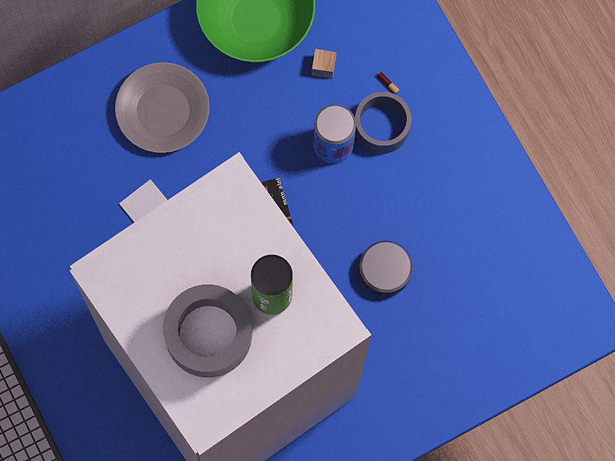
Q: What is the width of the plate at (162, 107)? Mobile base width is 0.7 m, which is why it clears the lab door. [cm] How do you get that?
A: Depth: about 317.4 cm
Opposite edges: (129, 140), (195, 74)
Size in pixels = sqrt((195 - 129)^2 + (140 - 74)^2) = 93 px
Focal length: about 1940 px
True size = depth * size in pixels / focal length = 317.4 * 93 / 1940 = 15.2 cm
